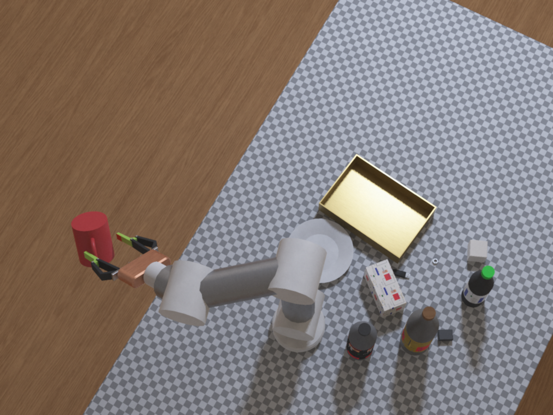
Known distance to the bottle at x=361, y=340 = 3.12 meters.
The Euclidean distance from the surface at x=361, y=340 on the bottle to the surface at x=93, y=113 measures 2.19 meters.
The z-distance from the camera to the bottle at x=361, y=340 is 3.12 meters.
